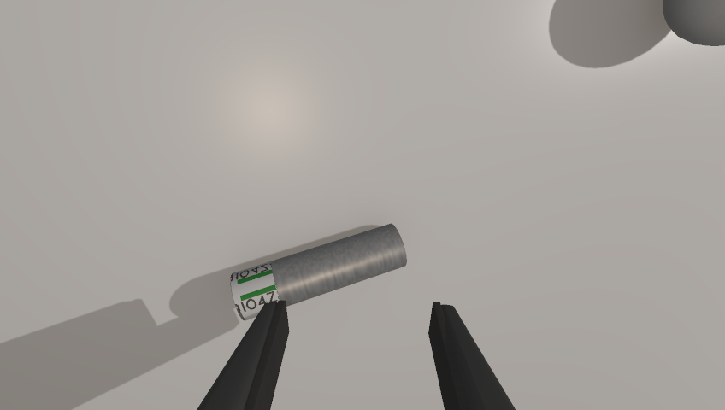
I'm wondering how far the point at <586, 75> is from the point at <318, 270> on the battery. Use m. Roughly 0.141 m in a straight line.
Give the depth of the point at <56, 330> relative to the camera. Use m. 0.124 m.
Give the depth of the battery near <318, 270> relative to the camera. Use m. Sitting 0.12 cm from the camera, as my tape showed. That 0.12 cm doesn't fit this picture. I'd estimate 0.125 m.
